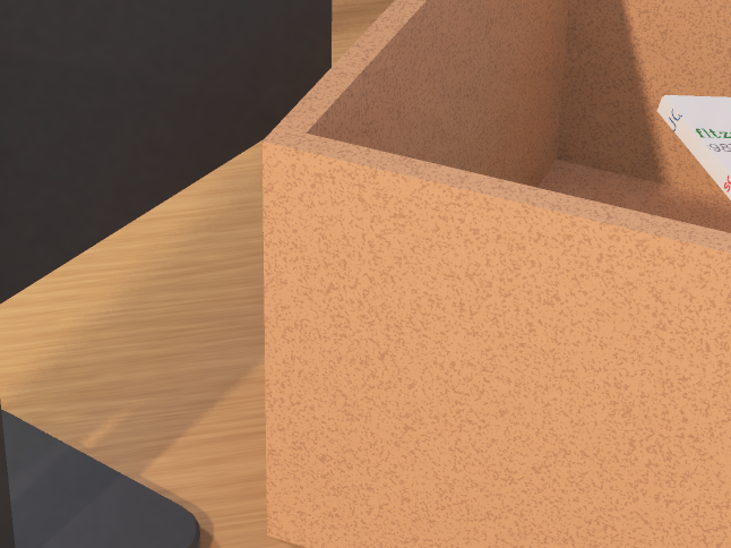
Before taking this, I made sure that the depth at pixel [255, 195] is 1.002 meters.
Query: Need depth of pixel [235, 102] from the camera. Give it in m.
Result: Depth: 0.814 meters.
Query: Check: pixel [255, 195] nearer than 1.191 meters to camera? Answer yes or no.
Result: yes
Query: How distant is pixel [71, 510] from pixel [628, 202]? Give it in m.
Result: It comes to 0.335 meters.
